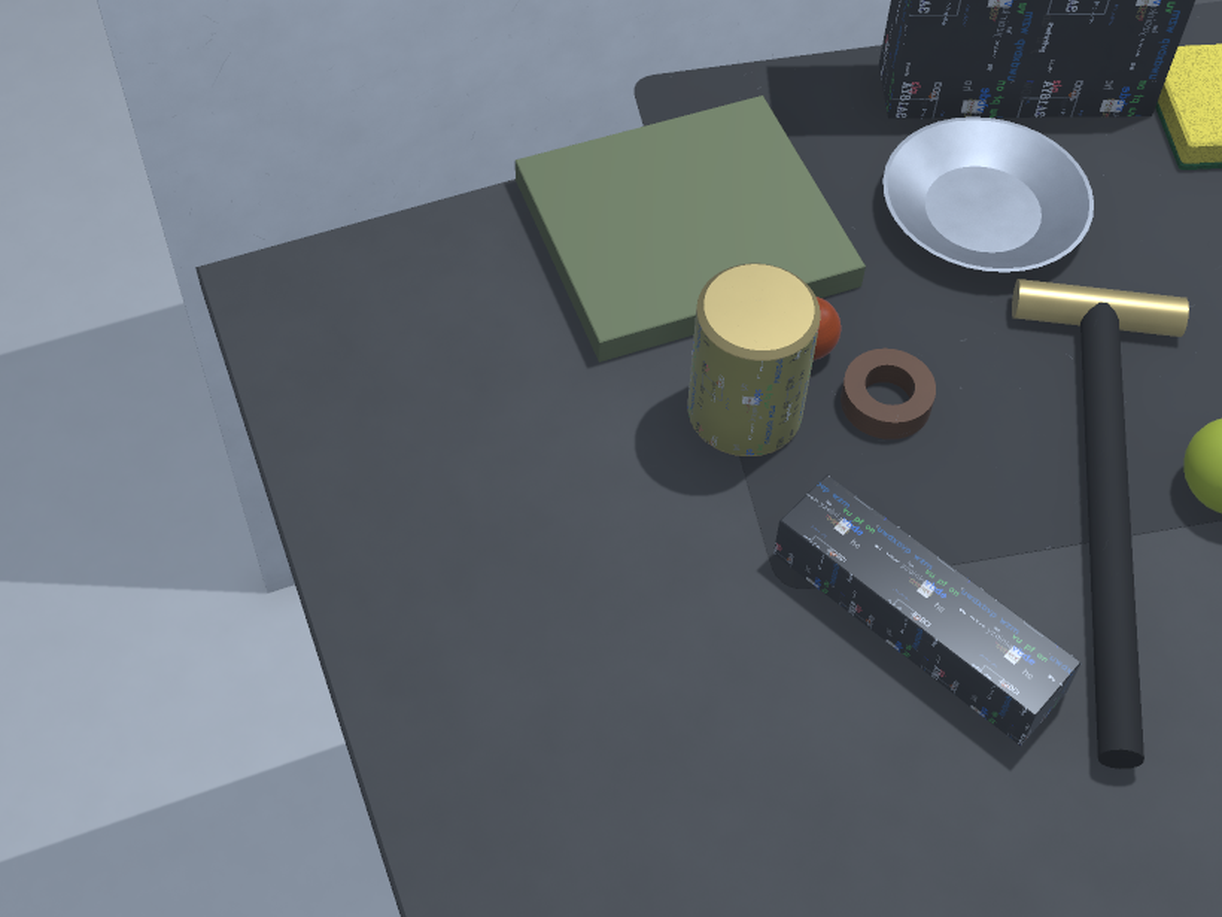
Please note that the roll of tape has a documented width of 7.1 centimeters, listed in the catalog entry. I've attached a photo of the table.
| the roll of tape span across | 7.1 centimeters |
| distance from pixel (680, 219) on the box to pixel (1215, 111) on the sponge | 50.7 centimeters |
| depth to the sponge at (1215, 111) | 156.4 centimeters |
